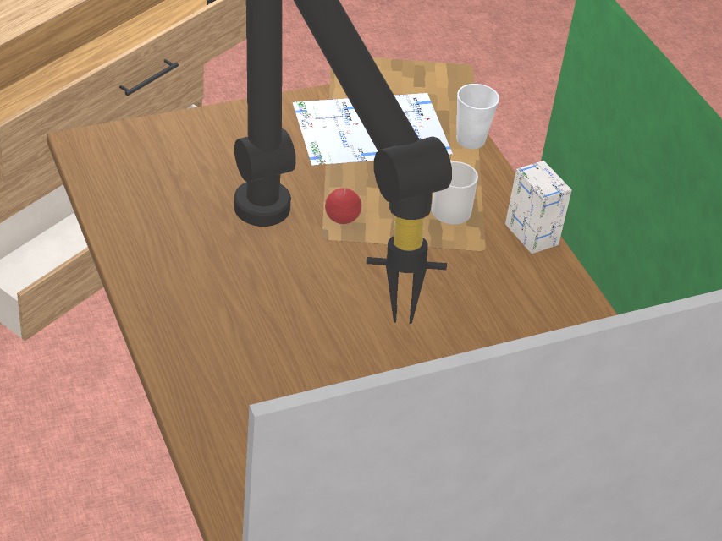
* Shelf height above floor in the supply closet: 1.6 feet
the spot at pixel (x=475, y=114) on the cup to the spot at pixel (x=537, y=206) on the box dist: 1 foot
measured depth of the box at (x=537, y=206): 9.1 feet
